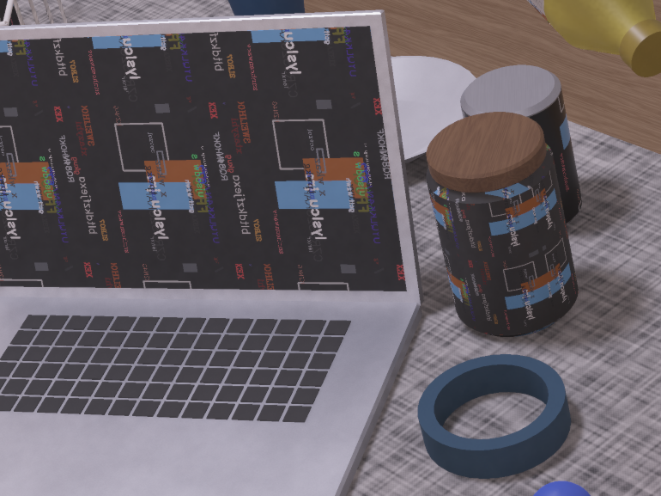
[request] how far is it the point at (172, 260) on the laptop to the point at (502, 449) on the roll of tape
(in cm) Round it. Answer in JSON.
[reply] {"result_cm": 34}
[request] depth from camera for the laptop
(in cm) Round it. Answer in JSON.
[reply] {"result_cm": 162}
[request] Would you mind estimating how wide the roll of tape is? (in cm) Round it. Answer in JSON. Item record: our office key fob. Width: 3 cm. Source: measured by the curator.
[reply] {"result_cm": 10}
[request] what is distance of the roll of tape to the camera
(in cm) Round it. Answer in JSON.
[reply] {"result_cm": 139}
